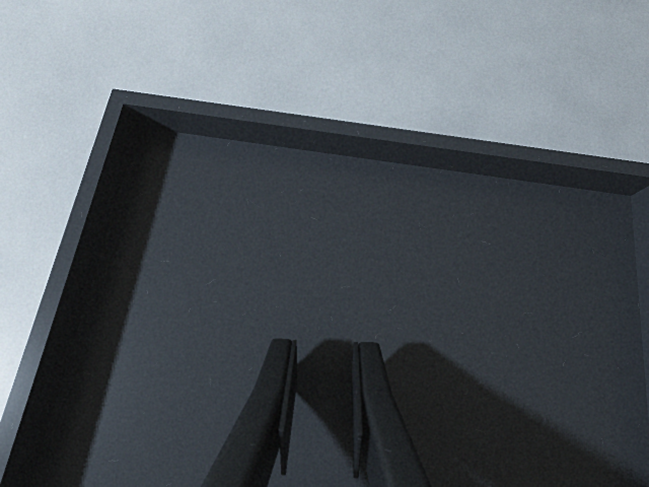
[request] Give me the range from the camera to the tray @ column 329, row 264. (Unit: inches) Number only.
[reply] 5.8
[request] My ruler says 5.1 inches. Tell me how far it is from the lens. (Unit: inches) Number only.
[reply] 5.1
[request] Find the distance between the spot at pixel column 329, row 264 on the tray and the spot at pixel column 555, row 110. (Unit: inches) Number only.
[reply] 3.9
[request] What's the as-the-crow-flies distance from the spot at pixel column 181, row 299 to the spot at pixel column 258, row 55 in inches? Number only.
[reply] 3.6
